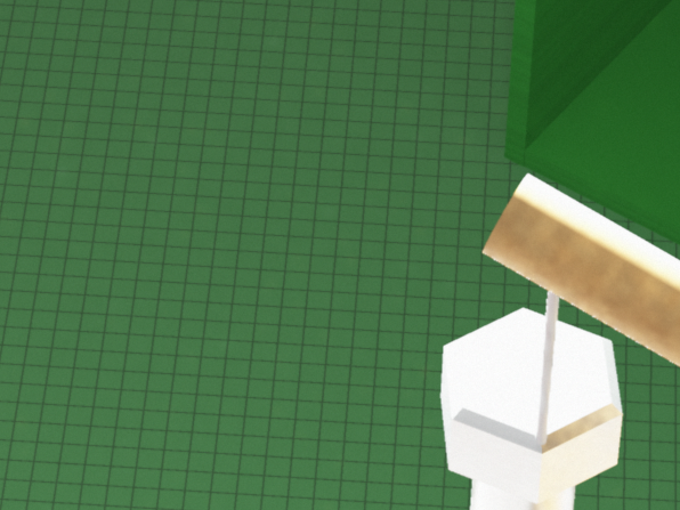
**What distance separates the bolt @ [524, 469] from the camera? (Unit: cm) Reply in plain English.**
Estimated at 56.7 cm.

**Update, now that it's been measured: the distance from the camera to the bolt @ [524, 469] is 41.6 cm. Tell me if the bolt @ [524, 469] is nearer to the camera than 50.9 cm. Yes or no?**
yes

